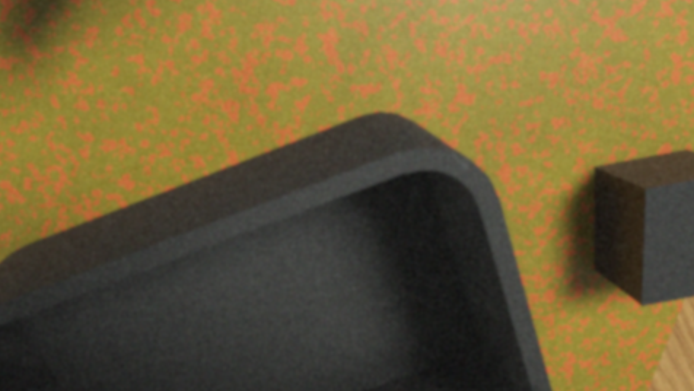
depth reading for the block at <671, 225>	13.6cm
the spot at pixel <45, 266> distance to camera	10.8cm
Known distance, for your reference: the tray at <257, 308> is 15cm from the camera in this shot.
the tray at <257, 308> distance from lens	15cm
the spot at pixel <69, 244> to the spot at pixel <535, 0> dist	14.1cm
